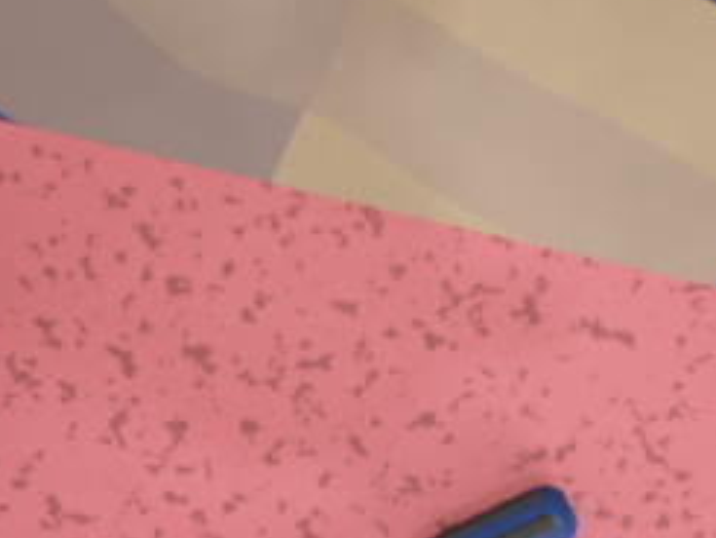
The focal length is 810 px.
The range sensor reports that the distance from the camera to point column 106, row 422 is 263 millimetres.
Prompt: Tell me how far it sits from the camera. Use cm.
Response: 26.3 centimeters

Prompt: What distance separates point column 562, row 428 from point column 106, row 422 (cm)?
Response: roughly 14.8 centimeters

